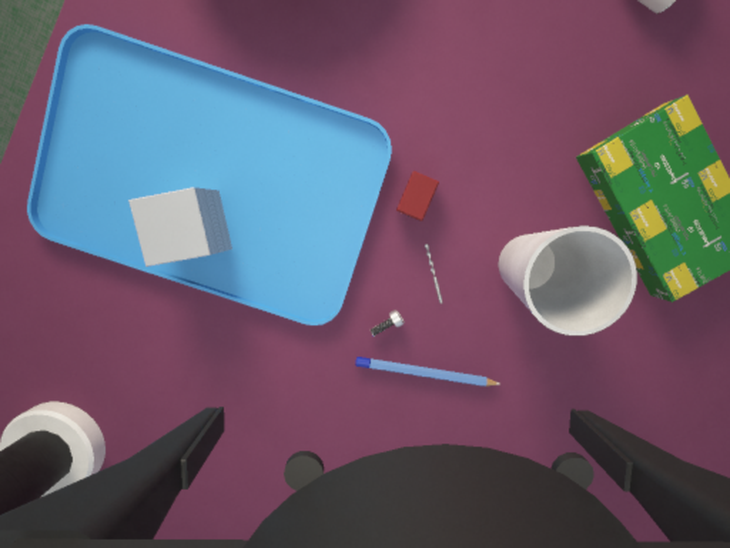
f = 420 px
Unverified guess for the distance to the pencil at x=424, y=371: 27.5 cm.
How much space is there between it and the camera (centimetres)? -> 38.4 cm
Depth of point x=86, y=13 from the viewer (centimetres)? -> 35.5 cm
